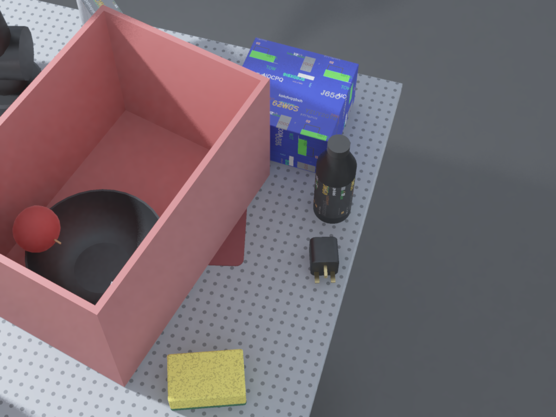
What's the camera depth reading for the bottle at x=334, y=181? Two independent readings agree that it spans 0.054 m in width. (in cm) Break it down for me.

Real size = 5.4 cm (given)
Endpoints: (315, 177), (354, 180)
Size in pixels = √((354 - 315)² + (180 - 177)²) = 39 px
Focal length ≈ 920 px
Distance from the camera = focal length × real size / size in pixels = 920 × 5.4 / 39 = 127.4 cm
